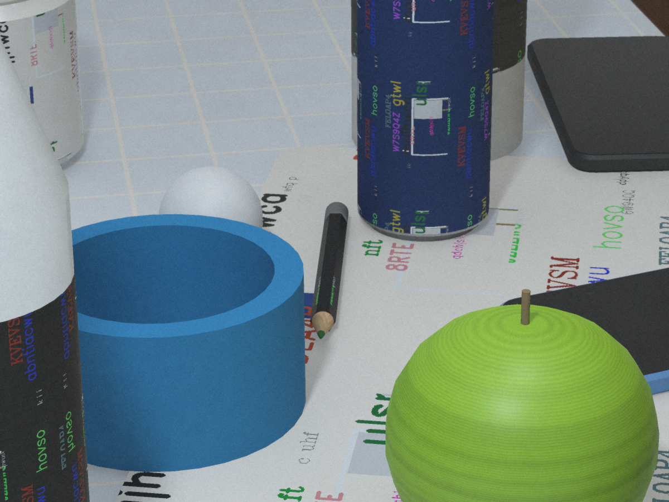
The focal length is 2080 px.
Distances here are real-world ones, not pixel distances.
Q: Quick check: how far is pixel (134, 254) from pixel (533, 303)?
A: 146 millimeters.
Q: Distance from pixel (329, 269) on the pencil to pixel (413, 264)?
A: 40 millimeters.
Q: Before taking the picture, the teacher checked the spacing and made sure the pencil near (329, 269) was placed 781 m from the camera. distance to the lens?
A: I think there's been a mix-up: it looks like 781 millimeters, not 781 m.
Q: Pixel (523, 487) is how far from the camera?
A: 573 millimeters.
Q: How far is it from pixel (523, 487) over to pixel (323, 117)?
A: 404 millimeters.
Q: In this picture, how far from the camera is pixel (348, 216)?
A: 847 millimeters.
